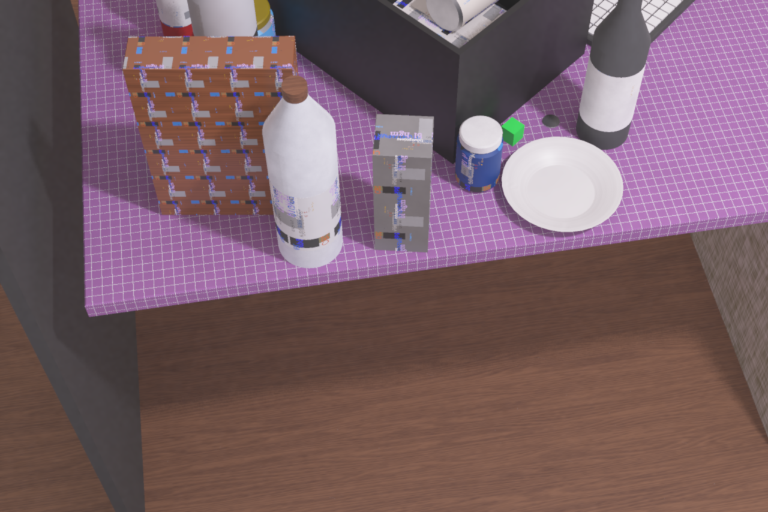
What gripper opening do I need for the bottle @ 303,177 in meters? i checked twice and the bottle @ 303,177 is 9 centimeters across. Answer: 0.09 m.
